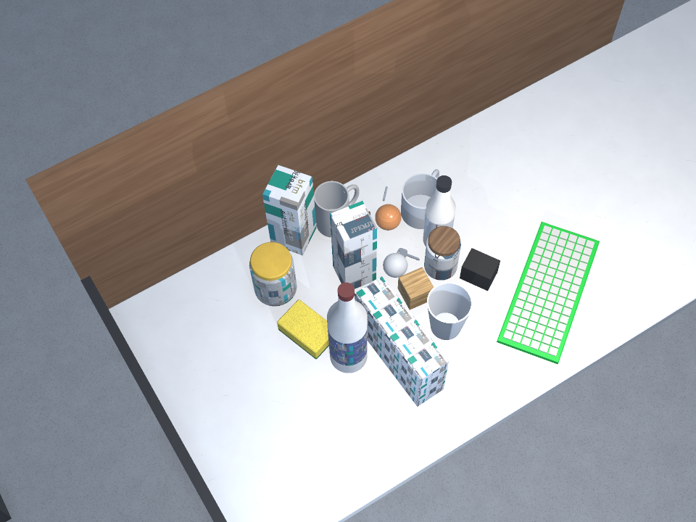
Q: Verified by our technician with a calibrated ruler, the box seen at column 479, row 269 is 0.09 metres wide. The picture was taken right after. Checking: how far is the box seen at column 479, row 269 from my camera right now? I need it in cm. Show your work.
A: True span ≈ 9.0 cm, as given
Edge pixels: (464, 262), (494, 276)
Span in pixels = √((494 − 464)² + (276 − 262)²) = 33 px
Focal length ≈ 1000 px
Depth = focal length × true span / span in pixels = 1000 × 9.0 / 33 = 272.7 cm
